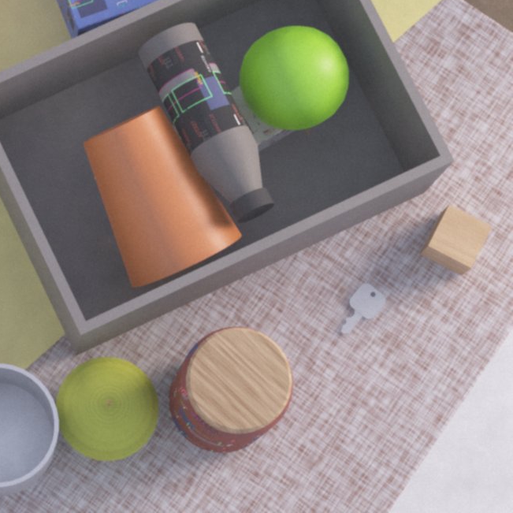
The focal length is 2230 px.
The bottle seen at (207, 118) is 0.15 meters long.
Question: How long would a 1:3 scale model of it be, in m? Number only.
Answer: 0.05

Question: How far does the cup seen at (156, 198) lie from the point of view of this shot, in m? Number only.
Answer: 1.58

